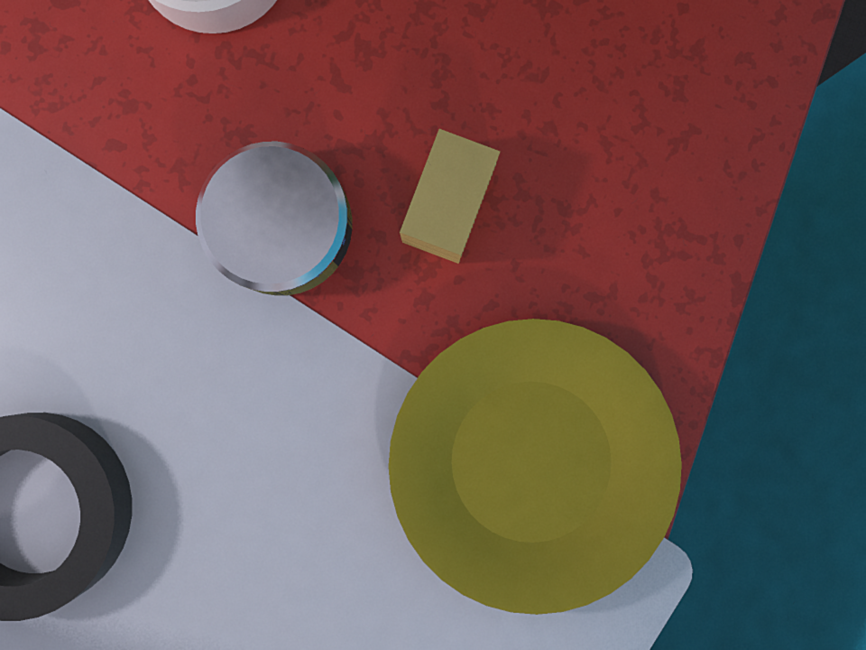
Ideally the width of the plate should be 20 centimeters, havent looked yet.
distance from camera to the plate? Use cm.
Approximately 42 cm
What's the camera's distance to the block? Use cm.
Approximately 39.5 cm
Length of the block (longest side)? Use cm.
Approximately 6.6 cm
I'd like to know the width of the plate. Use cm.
Approximately 16.6 cm
